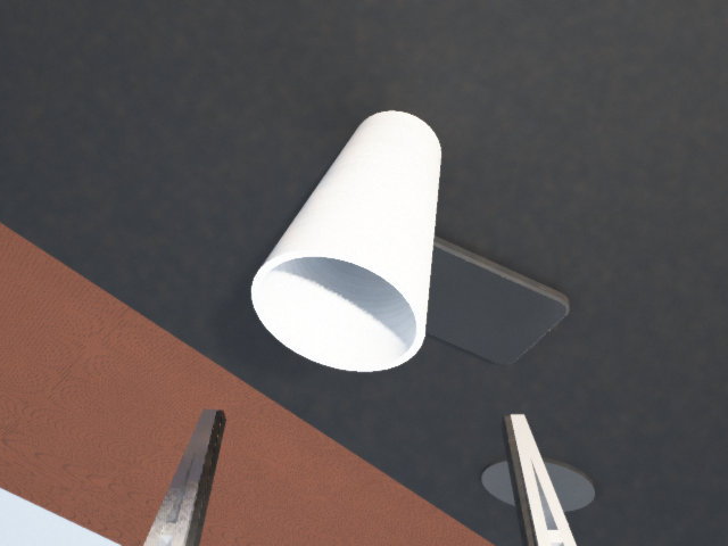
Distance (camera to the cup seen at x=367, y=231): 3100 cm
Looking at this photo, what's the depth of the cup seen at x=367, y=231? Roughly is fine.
I think there's been a mix-up: it looks like 19 cm, not 3100 cm.
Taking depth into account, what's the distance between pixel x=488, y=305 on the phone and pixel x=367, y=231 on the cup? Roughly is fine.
16 cm
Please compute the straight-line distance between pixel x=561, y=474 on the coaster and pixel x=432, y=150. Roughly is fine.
34 cm
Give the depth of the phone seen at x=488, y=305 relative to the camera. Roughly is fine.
33 cm
